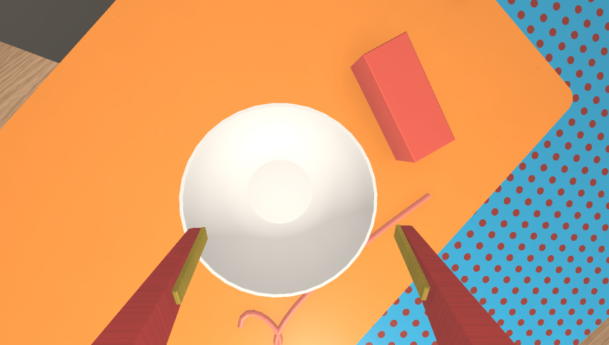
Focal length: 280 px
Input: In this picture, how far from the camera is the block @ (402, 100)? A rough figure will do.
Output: 11 inches
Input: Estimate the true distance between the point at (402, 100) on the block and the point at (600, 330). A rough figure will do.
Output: 68 inches
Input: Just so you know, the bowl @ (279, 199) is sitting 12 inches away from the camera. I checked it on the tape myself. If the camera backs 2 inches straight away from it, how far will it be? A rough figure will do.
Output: 14 inches
